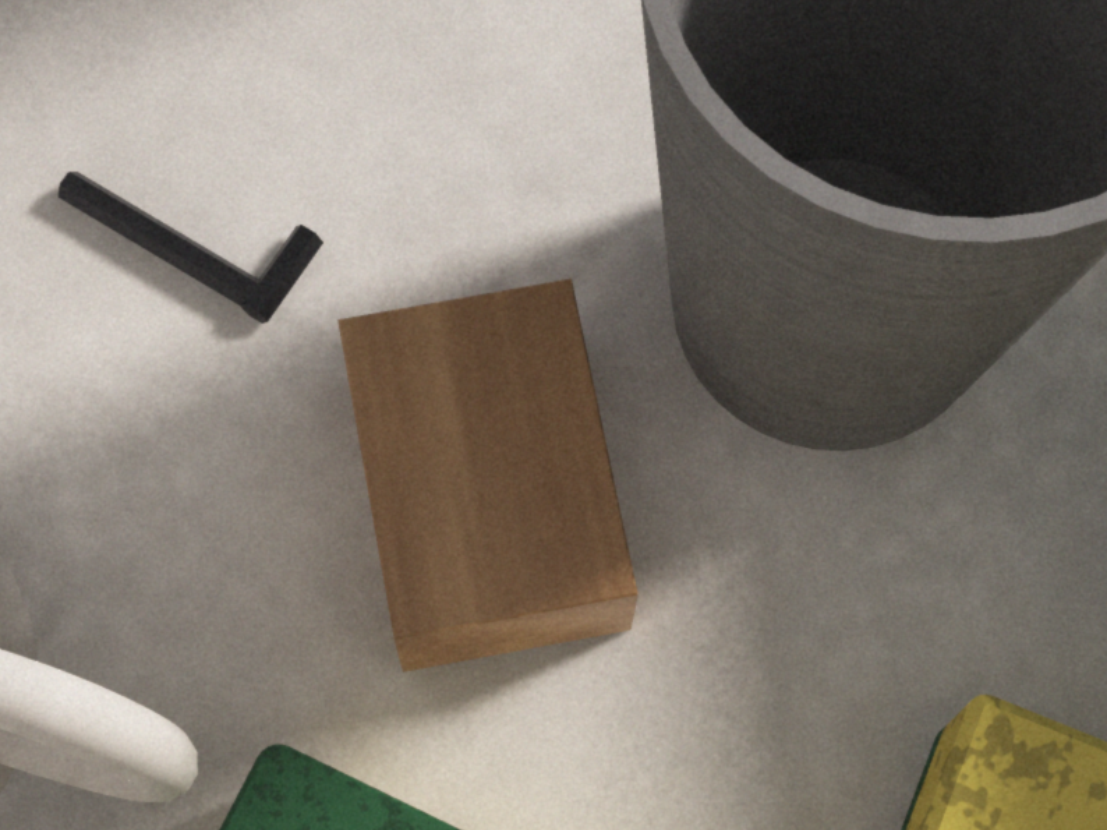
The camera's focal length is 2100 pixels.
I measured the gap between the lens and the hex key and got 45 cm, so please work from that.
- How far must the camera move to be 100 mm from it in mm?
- 350 mm.
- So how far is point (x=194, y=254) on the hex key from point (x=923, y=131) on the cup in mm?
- About 156 mm.
